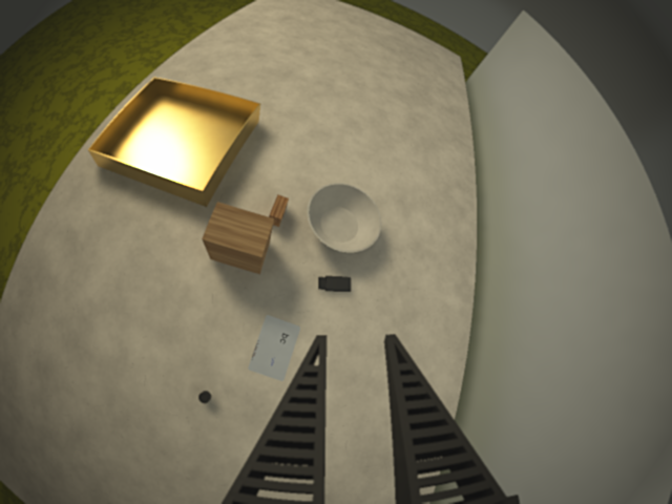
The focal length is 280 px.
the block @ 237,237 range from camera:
33.7 cm
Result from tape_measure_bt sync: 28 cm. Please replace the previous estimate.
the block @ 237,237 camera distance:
28 cm
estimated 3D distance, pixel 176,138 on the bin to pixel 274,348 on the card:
35 cm
